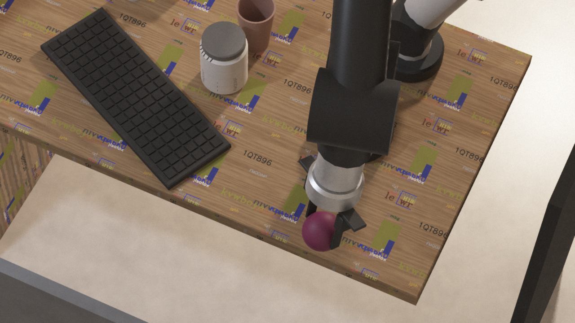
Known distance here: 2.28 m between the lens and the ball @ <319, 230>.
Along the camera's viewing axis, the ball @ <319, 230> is 2.28 m out.
